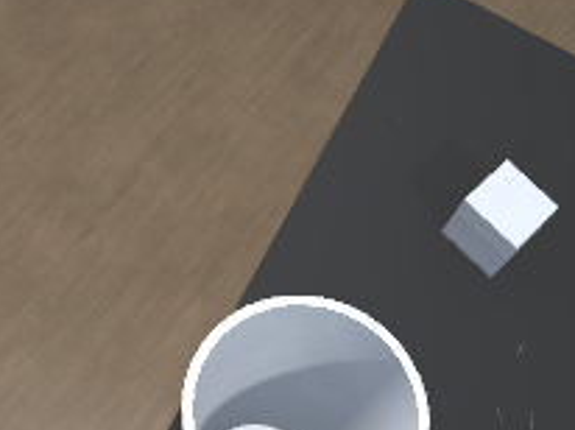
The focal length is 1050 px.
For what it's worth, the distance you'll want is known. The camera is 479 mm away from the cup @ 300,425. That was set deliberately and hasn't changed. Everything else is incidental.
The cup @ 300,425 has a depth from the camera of 479 mm.
